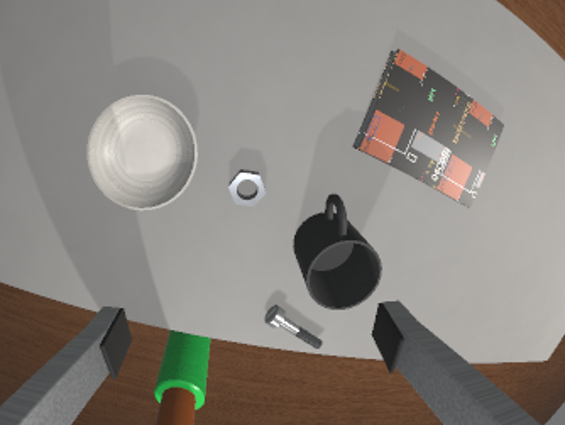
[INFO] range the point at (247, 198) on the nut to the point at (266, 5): 23 centimetres.
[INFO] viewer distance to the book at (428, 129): 37 centimetres.
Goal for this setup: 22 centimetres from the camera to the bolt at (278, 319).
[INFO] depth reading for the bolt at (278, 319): 42 centimetres.
